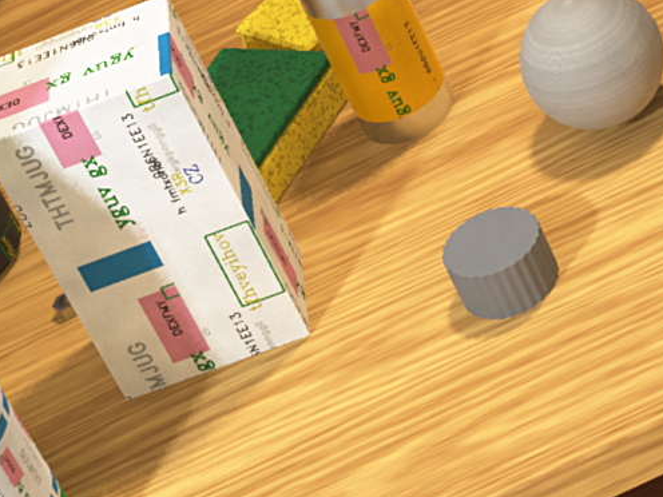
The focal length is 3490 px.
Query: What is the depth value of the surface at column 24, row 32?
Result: 6.4 feet
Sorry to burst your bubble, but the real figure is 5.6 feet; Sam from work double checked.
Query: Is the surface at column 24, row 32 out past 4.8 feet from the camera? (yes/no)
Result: Yes
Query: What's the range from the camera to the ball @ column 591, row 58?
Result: 4.7 feet
